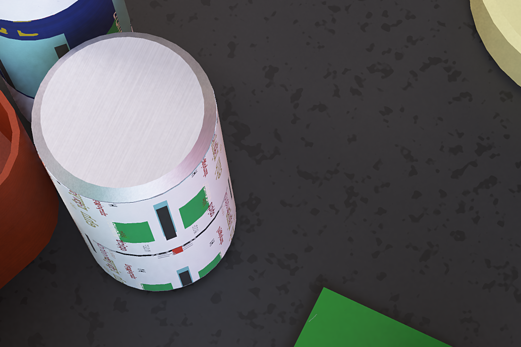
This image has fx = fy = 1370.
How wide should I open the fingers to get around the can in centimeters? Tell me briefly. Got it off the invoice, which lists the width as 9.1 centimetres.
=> 9.1 centimetres
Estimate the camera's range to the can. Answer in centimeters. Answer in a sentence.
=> The camera is 65.9 centimetres from the can.
